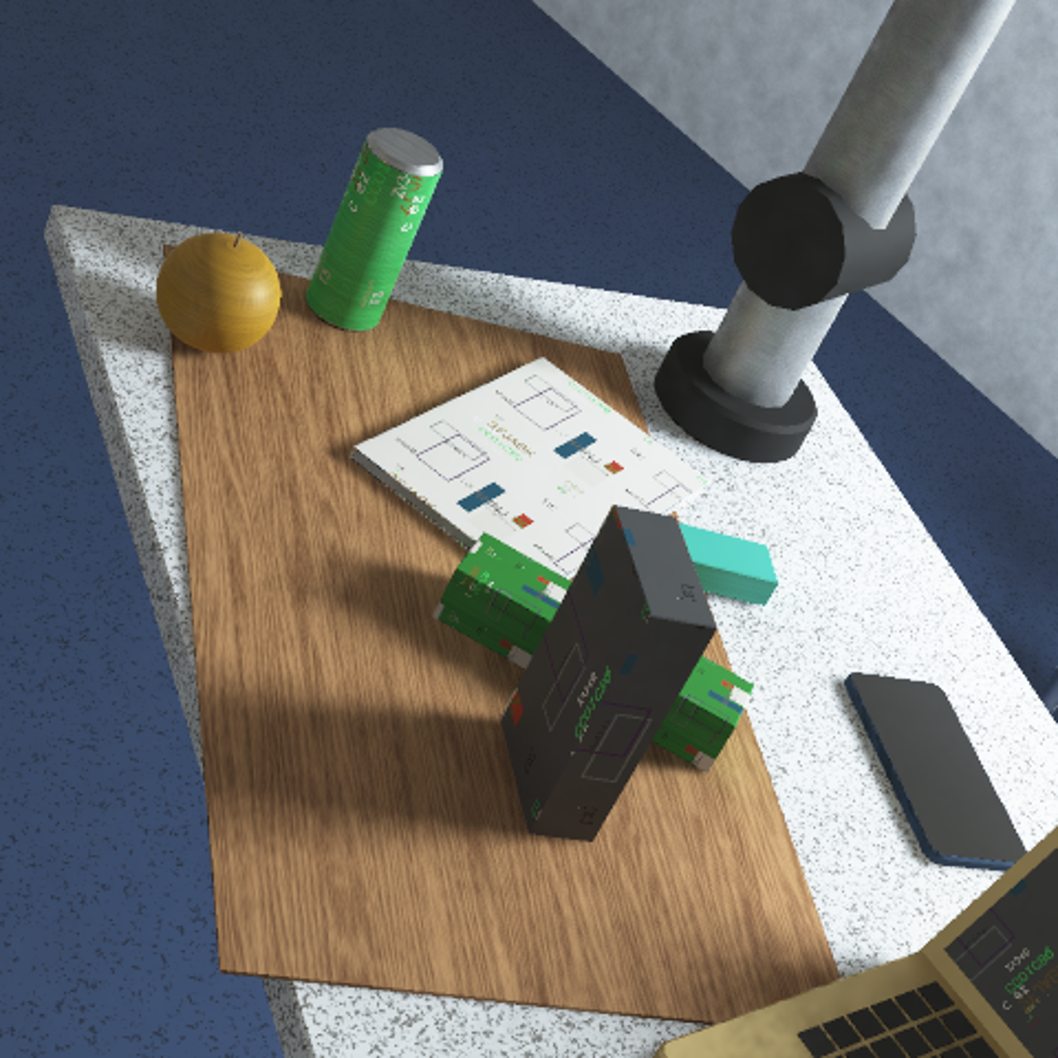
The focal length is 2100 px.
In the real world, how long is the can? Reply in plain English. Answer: It's about 0.14 metres long.
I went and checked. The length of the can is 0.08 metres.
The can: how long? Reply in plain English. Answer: 0.08 metres, as you mentioned.
